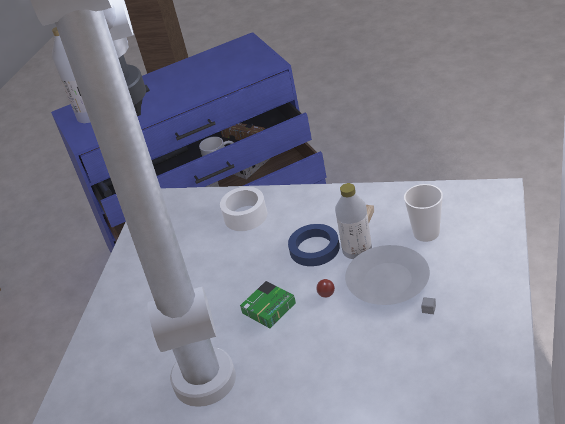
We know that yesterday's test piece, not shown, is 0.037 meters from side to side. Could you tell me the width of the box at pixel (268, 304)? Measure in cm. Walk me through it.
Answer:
Depth ≈ 168.1 cm
Edges: (253, 319), (282, 289)
Size in pixels = sqrt((282 - 253)^2 + (319 - 289)^2) = 42 px
Focal length ≈ 830 px
True size = depth * size in pixels / focal length = 168.1 * 42 / 830 = 8.5 cm
